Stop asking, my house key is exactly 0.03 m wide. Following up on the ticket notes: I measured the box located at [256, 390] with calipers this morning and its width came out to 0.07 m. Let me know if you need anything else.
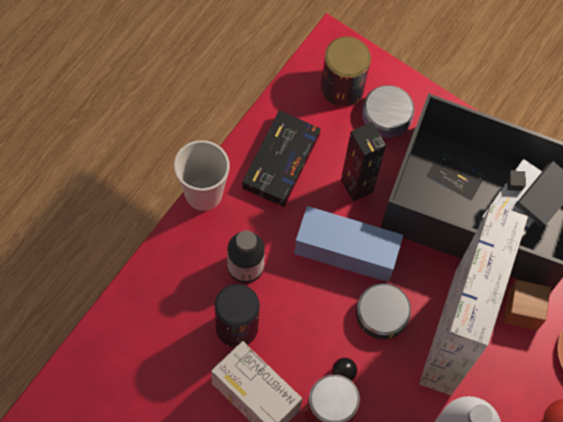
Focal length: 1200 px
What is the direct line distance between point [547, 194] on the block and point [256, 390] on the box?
0.51 m
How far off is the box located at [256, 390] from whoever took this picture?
1.63 m
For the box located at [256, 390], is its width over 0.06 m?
Yep
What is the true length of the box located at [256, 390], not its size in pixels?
0.12 m
